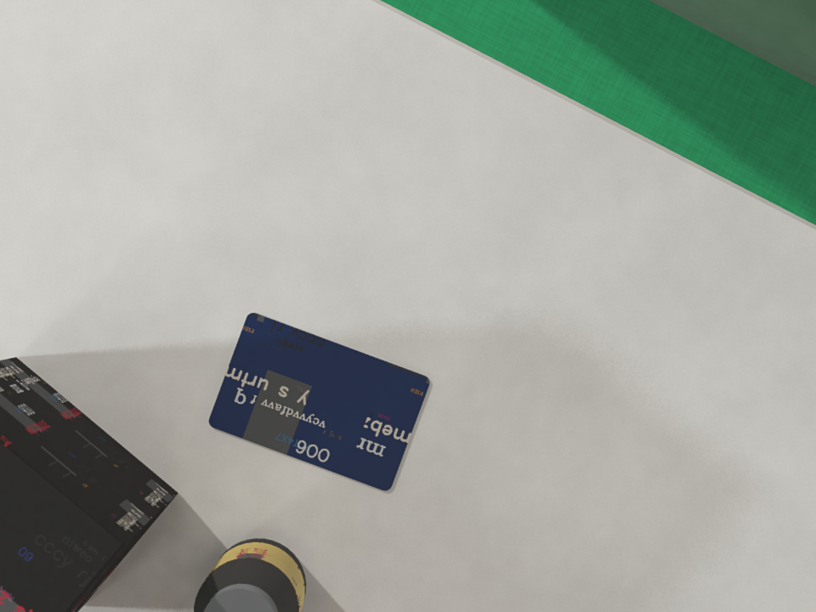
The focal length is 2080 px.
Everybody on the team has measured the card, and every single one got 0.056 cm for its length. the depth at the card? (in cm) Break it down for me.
0.056 cm can't be right, so I'll go by the picture.
Physical size ≈ 8.5 cm
Edges: (228, 368), (410, 435)
Size in the image = √((410 − 228)² + (435 − 368)²) = 194 px
Depth = focal length × physical size / size in the image = 2080 × 8.5 / 194 = 91.1 cm
